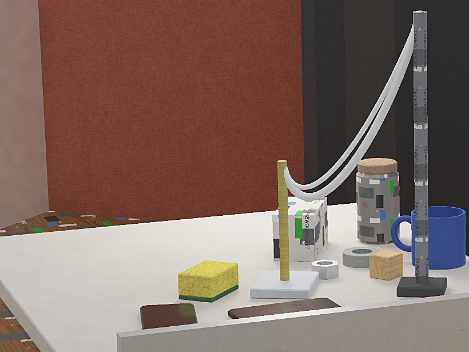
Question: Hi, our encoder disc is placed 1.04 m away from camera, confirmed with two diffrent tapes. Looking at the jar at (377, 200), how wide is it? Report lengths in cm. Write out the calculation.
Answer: Distance from the camera: about 315.3 cm
Edge pixels: (357, 201), (399, 201)
Span in the image = 399 - 357 = 42 px
Focal length: about 1980 px
True span = distance from the camera * span in the image / focal length = 315.3 * 42 / 1980 = 6.7 cm
